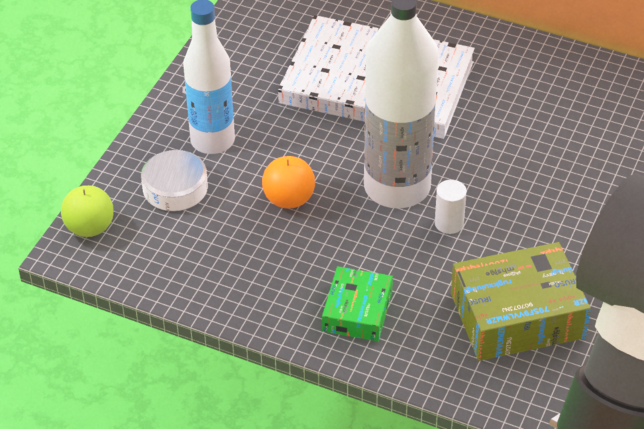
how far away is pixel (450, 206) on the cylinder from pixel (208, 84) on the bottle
0.35 m

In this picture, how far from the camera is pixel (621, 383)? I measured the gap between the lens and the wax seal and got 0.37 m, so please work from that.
1.34 m

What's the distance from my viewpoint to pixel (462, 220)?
2.14 m

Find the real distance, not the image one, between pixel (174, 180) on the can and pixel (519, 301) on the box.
0.48 m

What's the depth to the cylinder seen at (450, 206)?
2.11 m

